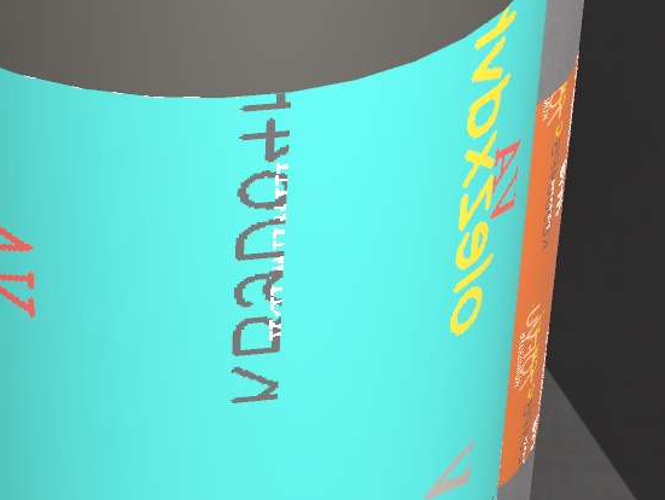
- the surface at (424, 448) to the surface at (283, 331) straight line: 3.4 cm.
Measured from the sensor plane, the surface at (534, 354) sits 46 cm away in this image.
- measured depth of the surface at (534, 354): 46 cm.
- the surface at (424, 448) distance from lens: 36.1 cm.
